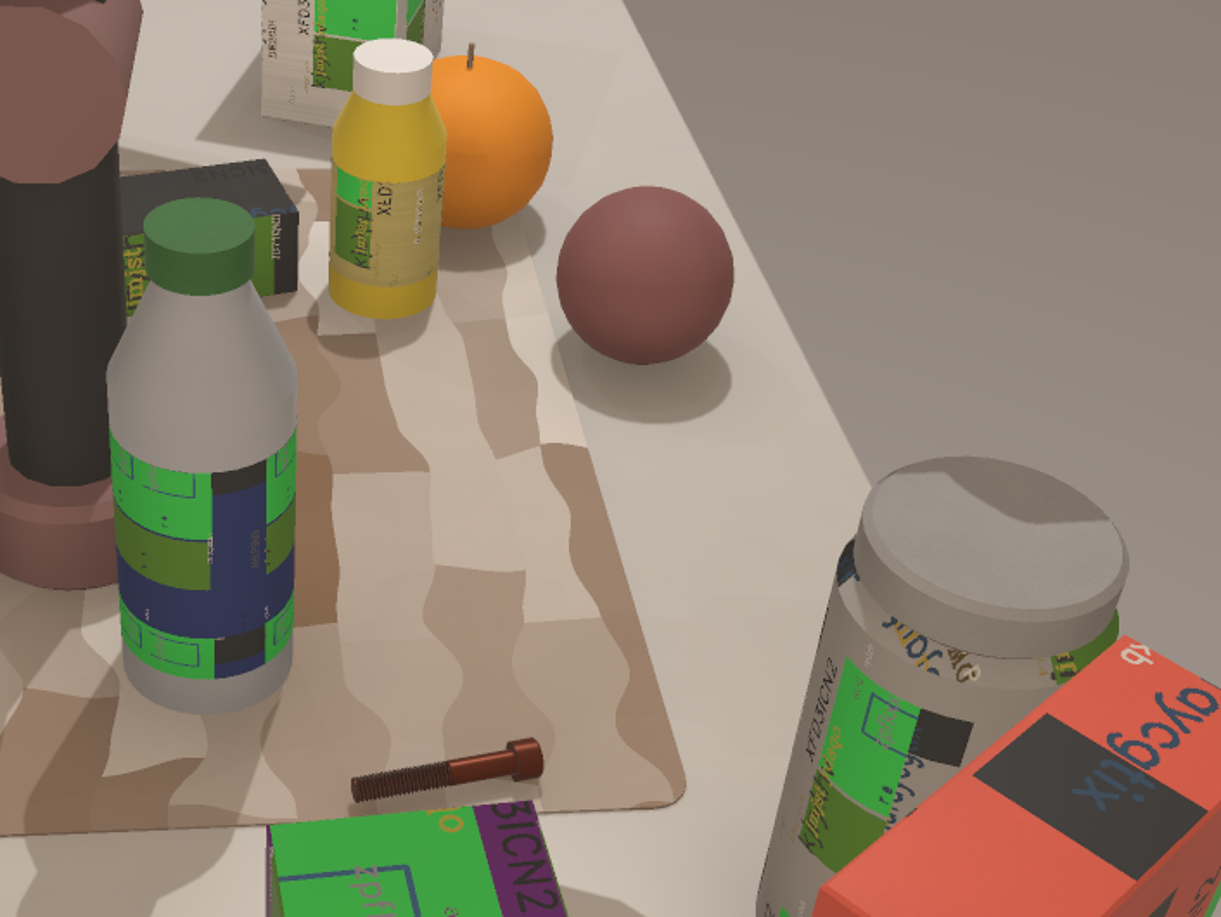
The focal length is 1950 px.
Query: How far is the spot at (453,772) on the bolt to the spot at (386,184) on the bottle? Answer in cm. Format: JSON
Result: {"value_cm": 26.7}
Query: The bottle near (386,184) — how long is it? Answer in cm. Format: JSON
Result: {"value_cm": 10.9}
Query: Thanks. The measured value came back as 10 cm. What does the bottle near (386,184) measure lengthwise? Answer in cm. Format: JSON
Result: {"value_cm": 10}
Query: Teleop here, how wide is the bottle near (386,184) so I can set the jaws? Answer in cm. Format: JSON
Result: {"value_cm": 4}
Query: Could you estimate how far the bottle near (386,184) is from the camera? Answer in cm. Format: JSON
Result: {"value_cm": 68.7}
